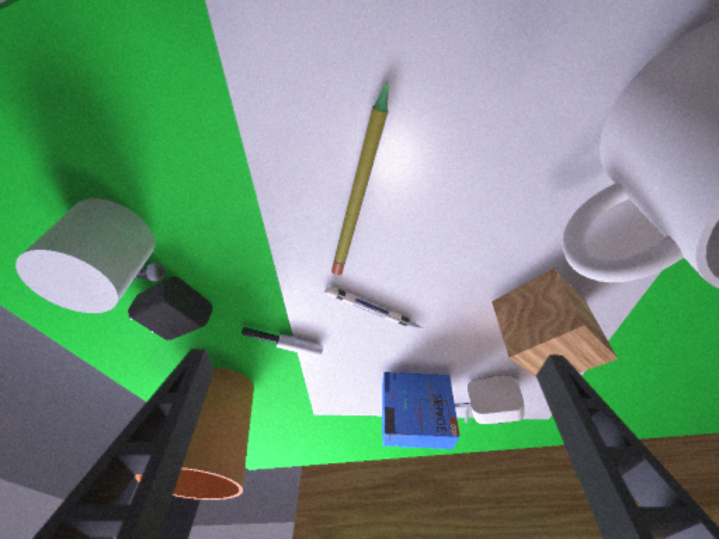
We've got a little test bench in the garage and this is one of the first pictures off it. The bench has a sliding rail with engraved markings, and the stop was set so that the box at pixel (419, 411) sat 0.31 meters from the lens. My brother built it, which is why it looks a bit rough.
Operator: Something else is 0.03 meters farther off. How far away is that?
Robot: That comes to 0.34 meters.
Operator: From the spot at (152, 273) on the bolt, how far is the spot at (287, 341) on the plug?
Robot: A straight line from the spot at (152, 273) on the bolt to the spot at (287, 341) on the plug would be 0.111 meters long.
